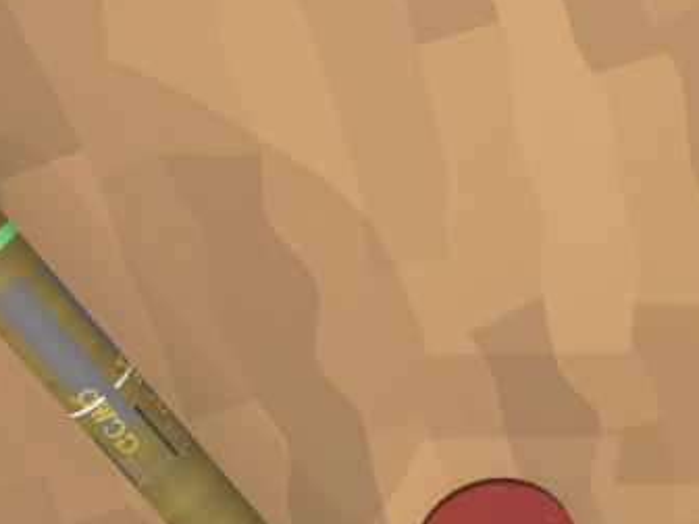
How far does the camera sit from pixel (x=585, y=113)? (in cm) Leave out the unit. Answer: 13.1
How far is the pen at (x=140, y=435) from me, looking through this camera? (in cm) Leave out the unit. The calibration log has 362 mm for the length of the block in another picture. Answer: 12.9
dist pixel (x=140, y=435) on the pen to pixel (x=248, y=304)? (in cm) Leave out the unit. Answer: 2.3
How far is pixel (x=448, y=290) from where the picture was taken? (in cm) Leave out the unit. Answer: 13.7
